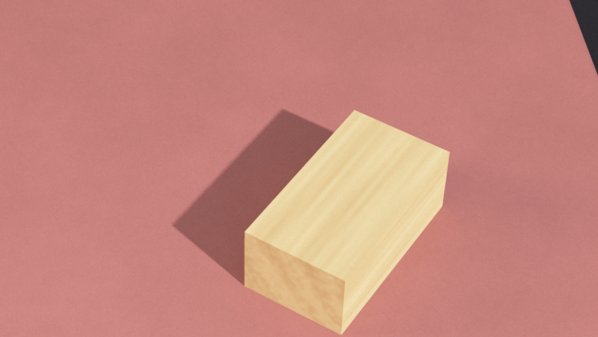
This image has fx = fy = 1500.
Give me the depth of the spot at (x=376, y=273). 464mm
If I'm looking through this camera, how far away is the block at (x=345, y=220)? 458mm
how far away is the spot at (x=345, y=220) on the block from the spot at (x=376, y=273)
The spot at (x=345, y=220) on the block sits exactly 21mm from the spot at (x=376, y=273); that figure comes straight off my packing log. 21mm
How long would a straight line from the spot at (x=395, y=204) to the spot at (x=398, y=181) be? 10mm
